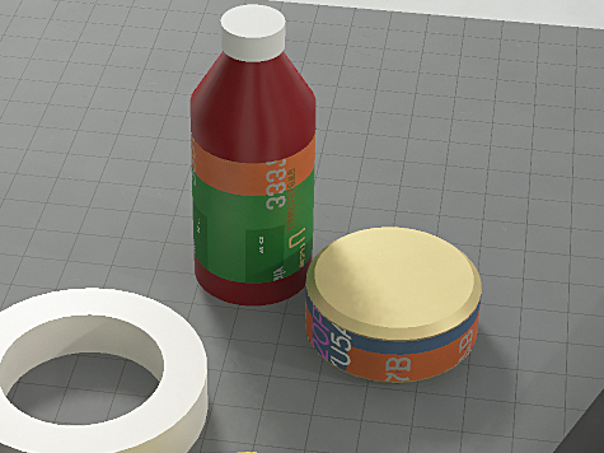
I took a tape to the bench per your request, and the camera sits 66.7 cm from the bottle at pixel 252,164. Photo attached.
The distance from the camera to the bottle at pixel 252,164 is 66.7 cm.
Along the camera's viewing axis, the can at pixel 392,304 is 66.8 cm out.
